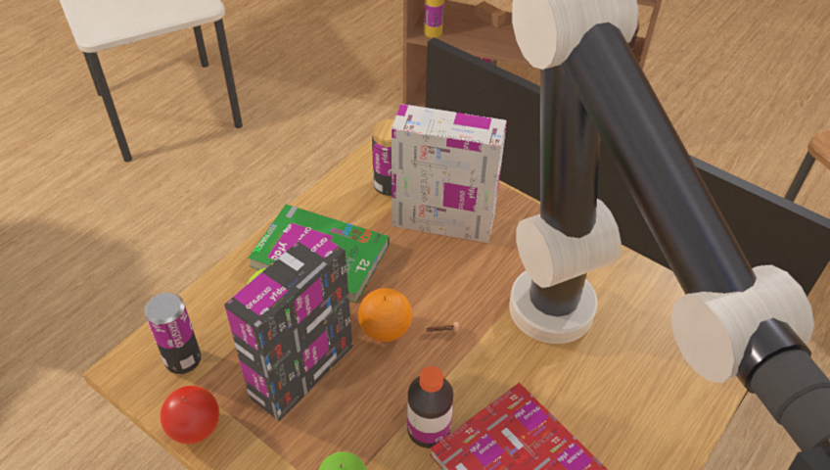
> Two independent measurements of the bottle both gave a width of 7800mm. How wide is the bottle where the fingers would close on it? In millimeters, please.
It looks closer to 57mm, so I'd double-check that 7800mm.
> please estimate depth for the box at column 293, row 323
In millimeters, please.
Somewhere near 1025mm.
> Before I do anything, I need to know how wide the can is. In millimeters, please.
Close to 51mm.
